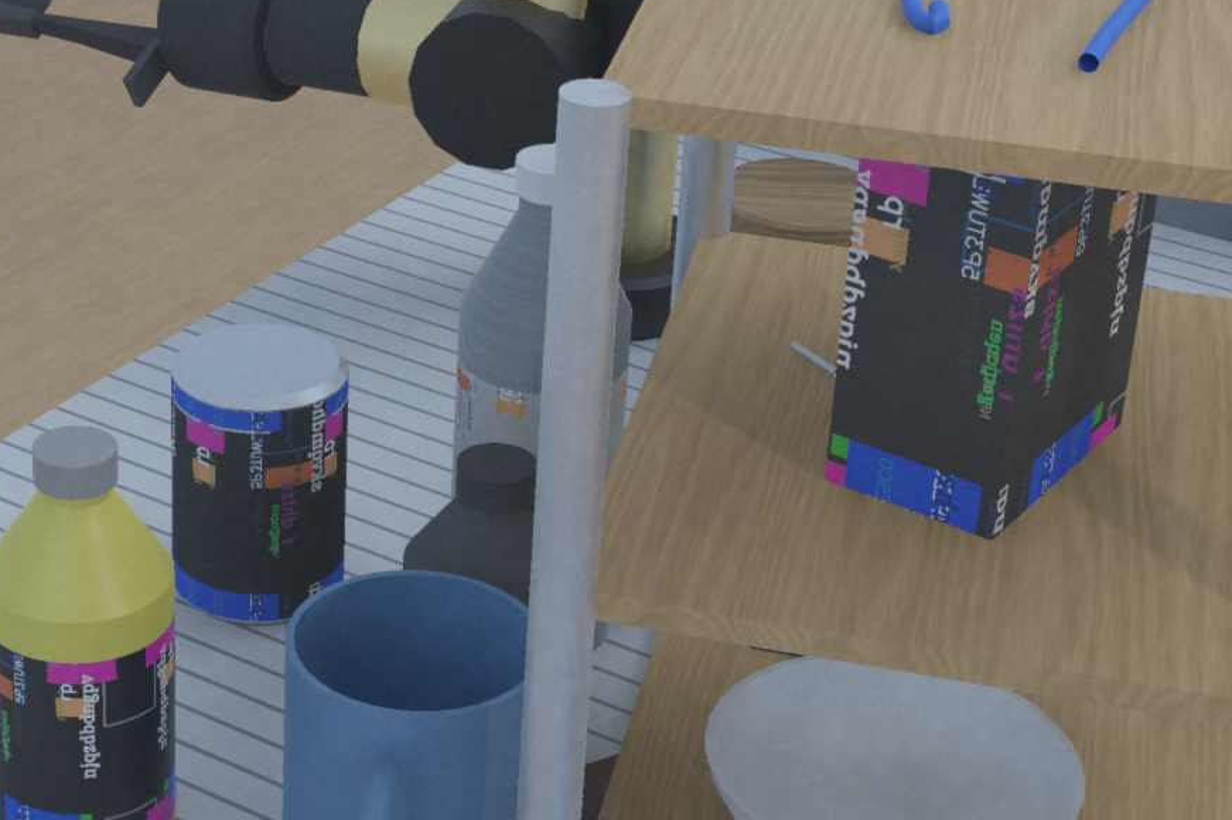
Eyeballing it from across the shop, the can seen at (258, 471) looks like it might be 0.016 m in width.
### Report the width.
0.072 m

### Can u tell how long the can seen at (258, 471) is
0.126 m

